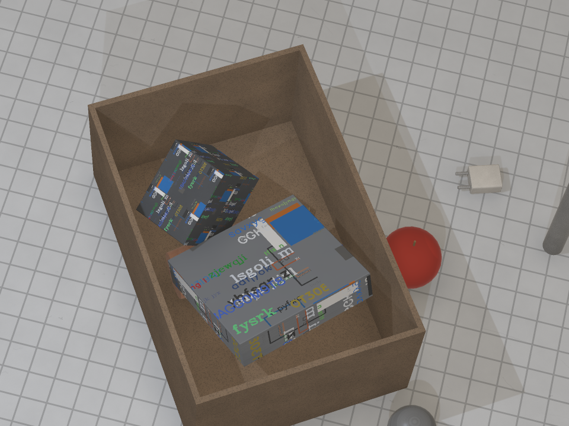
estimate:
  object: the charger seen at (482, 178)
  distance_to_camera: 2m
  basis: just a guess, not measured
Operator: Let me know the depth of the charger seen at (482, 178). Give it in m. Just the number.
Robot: 2.18
